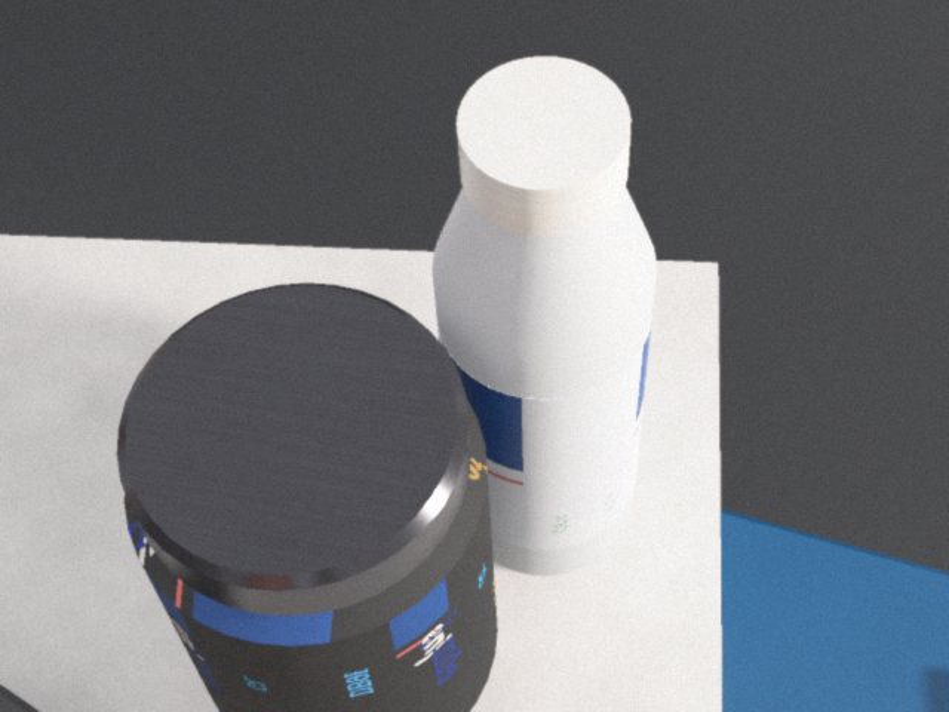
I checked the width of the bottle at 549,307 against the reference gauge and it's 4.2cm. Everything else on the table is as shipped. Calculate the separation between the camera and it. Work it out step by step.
Actual size ≈ 4.2 cm (given)
Opposite edges: (436, 306), (650, 325)
Size in the image = √((650 - 436)² + (325 - 306)²) = 215 px
Focal length ≈ 1560 px
Depth = focal length · actual size / size in the image = 1560 · 4.2 / 215 = 30.5 cm
